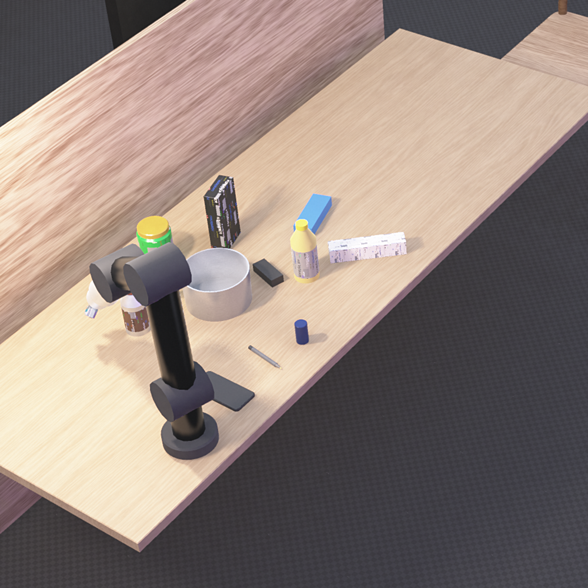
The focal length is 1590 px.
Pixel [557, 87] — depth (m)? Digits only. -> 4.5
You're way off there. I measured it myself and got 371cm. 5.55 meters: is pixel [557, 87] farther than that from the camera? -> No
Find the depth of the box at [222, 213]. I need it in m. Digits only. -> 3.28
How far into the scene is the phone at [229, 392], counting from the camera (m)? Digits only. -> 3
